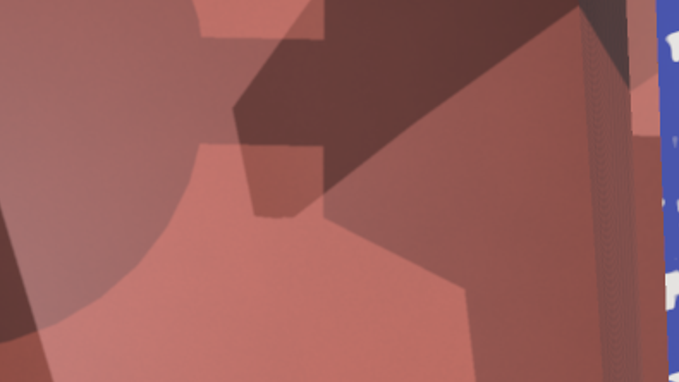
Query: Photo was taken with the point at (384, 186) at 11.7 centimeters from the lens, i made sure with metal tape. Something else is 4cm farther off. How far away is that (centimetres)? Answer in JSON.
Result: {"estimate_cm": 15.7}
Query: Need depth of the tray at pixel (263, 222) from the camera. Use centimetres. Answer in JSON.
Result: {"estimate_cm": 12}
